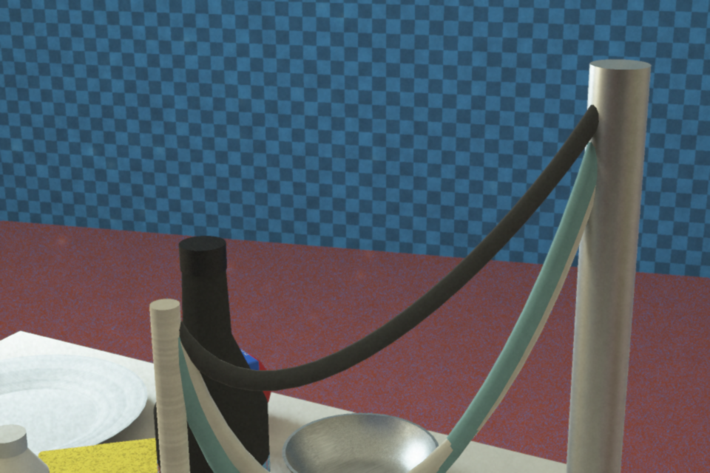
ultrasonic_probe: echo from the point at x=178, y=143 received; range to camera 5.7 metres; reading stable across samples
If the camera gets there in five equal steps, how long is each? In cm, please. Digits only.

114

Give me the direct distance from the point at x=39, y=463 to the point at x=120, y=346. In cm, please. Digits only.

342.5

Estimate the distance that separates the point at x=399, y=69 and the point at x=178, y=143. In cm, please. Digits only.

120.7

